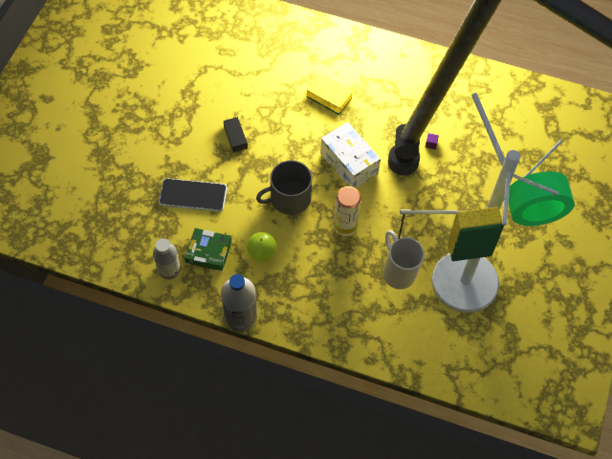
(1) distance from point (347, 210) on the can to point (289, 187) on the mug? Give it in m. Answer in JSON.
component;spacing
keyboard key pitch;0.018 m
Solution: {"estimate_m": 0.21}
